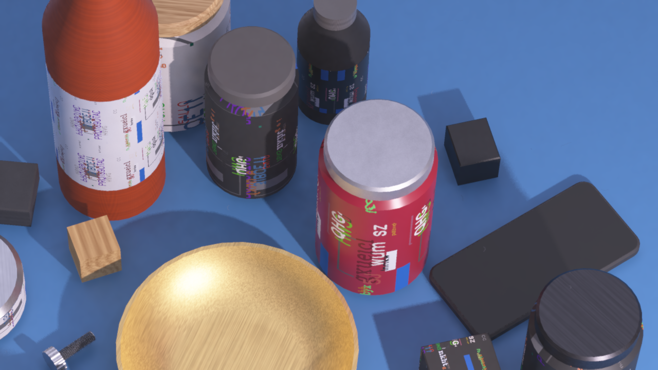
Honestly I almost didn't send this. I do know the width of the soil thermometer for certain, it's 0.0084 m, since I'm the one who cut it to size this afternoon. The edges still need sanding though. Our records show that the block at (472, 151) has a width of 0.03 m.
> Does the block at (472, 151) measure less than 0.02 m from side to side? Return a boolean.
false
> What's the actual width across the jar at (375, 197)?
around 0.06 m
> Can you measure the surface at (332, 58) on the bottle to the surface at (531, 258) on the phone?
around 0.16 m
